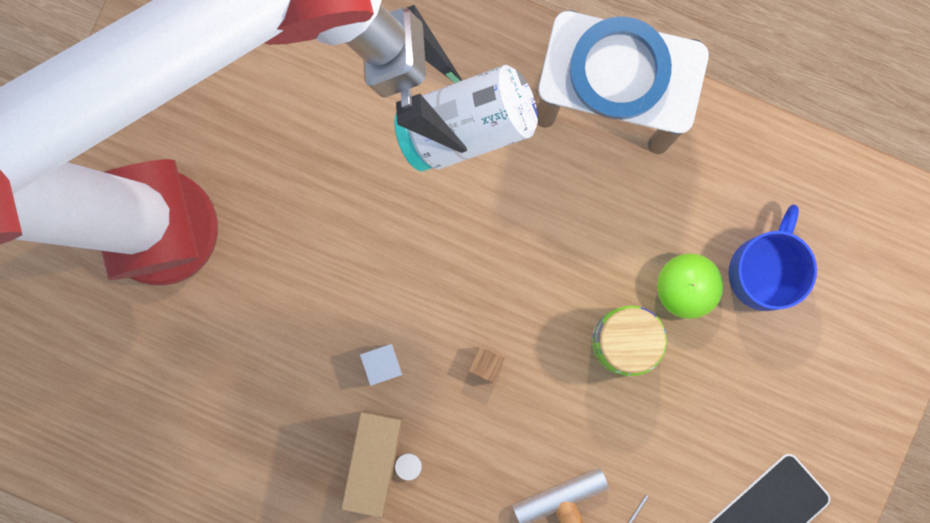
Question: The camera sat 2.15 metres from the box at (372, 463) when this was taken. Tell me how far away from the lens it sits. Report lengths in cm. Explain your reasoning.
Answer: Distance from the camera = 215.0 cm, as given
There's nothing to calculate: the depth is 215.0 cm.
